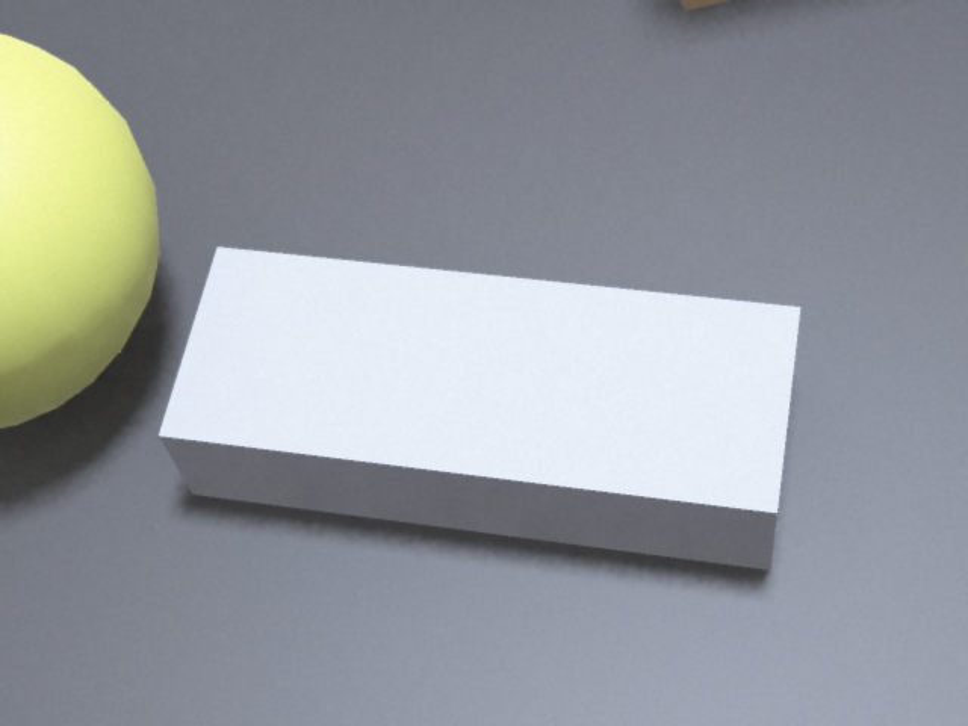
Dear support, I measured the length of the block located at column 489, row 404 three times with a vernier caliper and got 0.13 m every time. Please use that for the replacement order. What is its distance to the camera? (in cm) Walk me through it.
Actual span = 13.0 cm (from the question)
Edges: (178, 370), (784, 438)
Span in pixels = √((784 - 178)² + (438 - 370)²) = 610 px
Focal length ≈ 1700 px
Distance from the camera = focal length · actual span / span in pixels = 1700 · 13.0 / 610 = 36.2 cm
